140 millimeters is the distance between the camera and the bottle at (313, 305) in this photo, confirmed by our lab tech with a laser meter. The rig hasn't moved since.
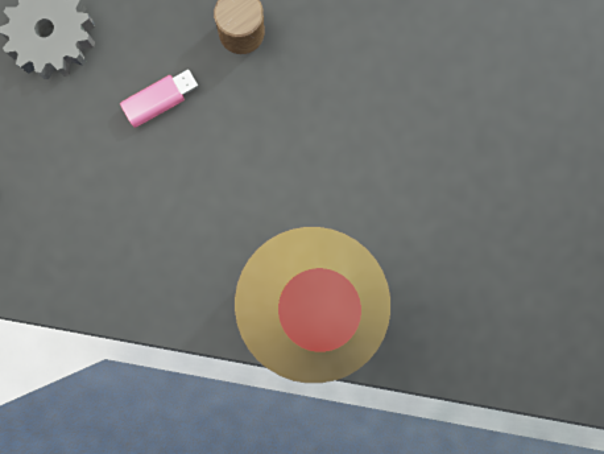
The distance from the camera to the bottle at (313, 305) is 140 millimeters.
